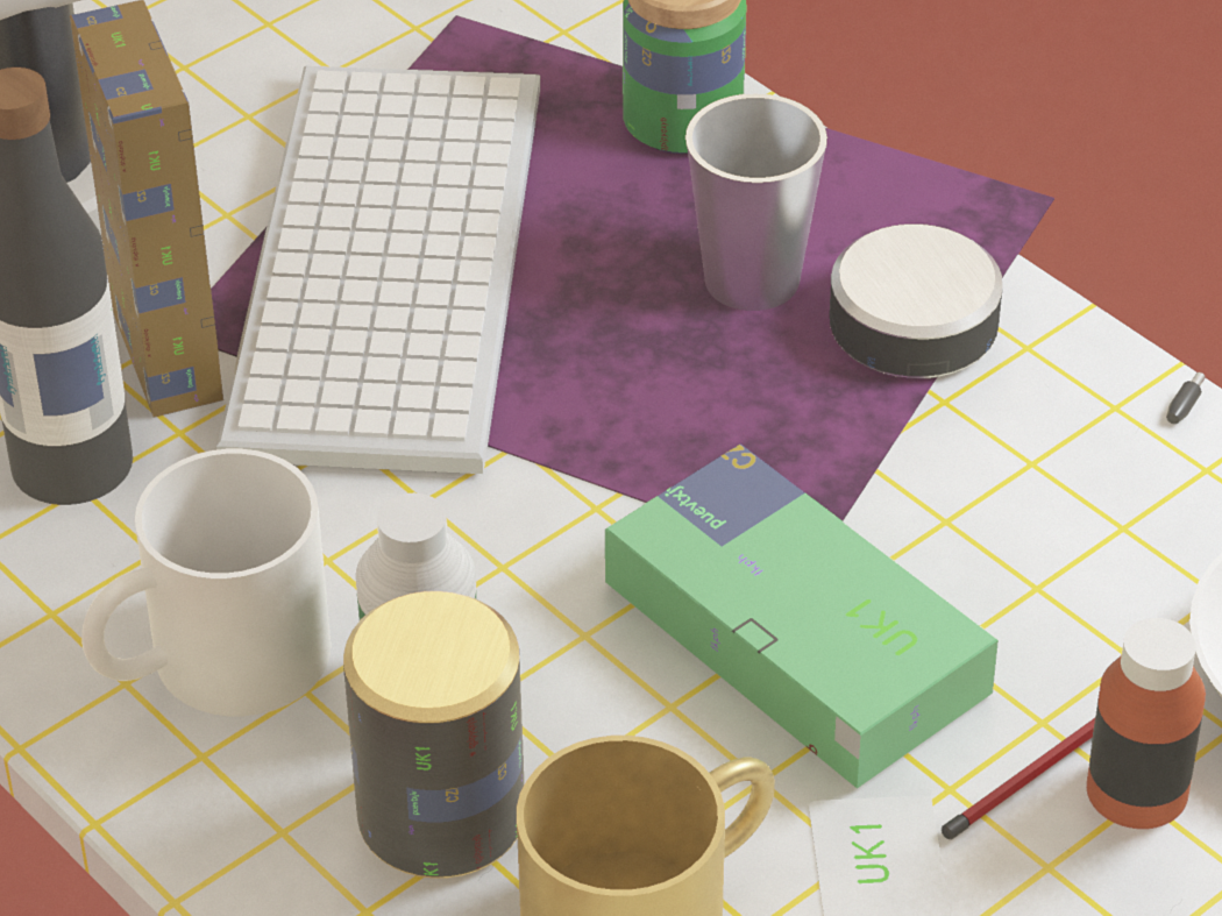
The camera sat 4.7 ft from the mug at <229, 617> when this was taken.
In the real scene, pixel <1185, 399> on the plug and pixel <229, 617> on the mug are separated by 1.5 ft, point to point.
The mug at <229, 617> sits 4.7 ft from the camera.
